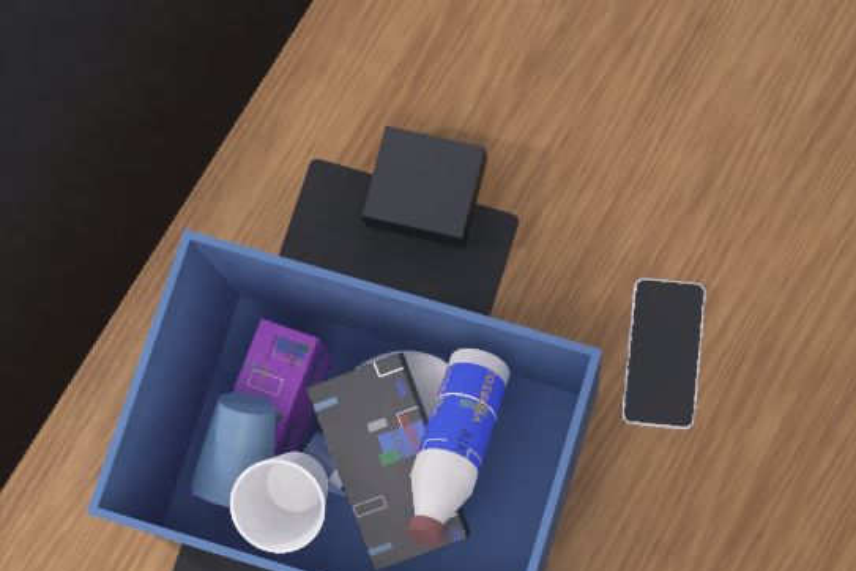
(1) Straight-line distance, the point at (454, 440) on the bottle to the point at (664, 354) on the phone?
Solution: Somewhere around 31 centimeters.
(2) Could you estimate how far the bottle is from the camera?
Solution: Close to 136 centimeters.
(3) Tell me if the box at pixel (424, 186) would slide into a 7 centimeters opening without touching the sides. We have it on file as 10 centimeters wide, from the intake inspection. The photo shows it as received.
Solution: no
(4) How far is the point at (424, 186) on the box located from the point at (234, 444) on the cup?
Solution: I get 32 centimeters.
